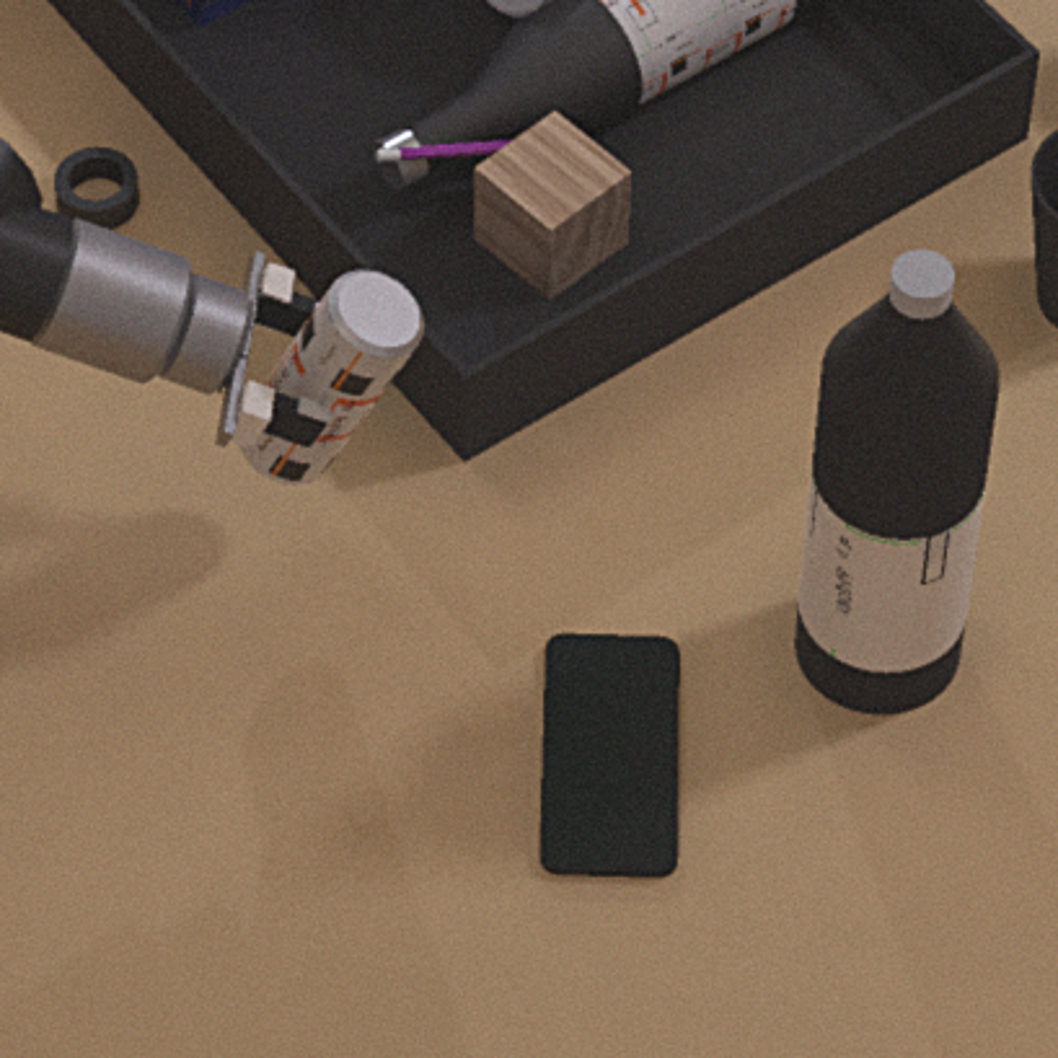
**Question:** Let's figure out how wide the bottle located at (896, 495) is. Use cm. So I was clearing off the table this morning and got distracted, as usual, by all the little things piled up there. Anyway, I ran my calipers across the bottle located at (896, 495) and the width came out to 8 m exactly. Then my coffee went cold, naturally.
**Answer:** I think there's been a mix-up: it looks like 8 centimetres, not 8 m.

